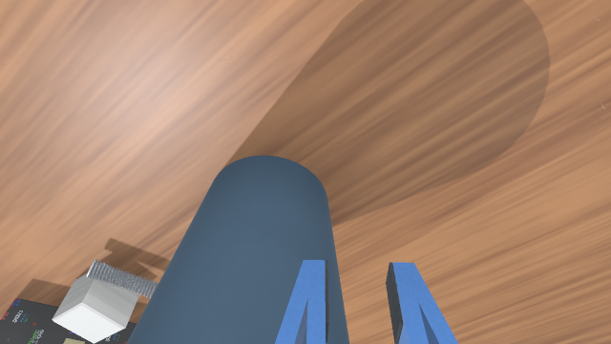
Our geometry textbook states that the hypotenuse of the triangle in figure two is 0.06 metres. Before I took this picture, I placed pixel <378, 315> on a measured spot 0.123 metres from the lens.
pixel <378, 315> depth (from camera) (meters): 0.123
